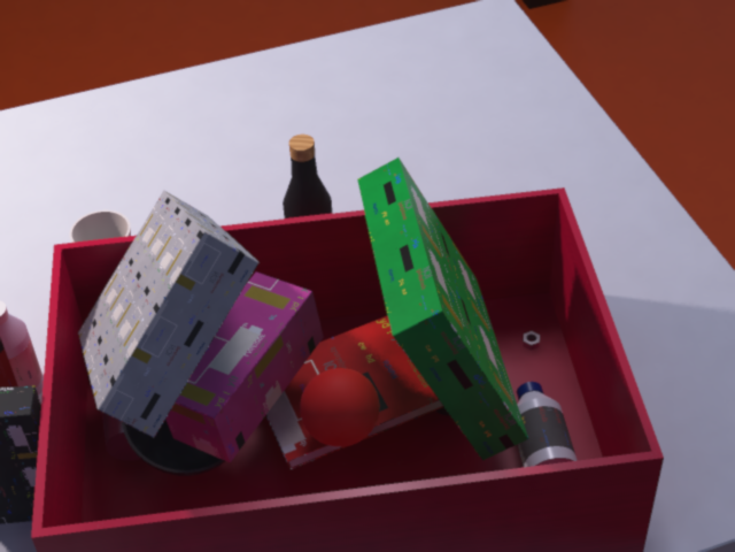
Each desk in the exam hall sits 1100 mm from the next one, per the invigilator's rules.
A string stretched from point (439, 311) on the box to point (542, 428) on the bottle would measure 264 mm.
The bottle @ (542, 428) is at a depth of 1359 mm.
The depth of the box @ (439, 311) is 1167 mm.
